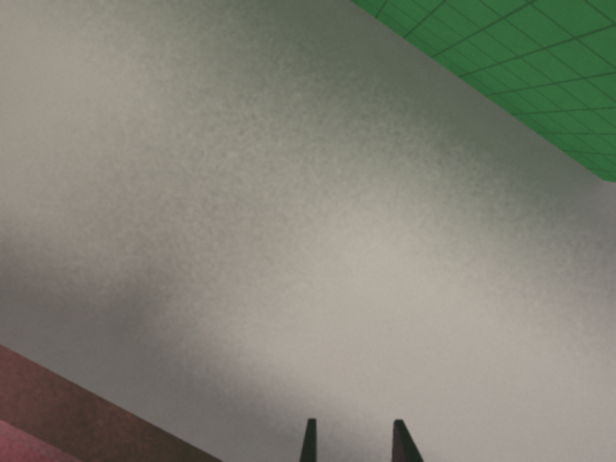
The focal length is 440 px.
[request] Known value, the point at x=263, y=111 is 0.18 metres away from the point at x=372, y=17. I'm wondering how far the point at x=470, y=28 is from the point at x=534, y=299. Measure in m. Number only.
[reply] 0.408
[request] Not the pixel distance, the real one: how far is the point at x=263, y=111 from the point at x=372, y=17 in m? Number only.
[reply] 0.18
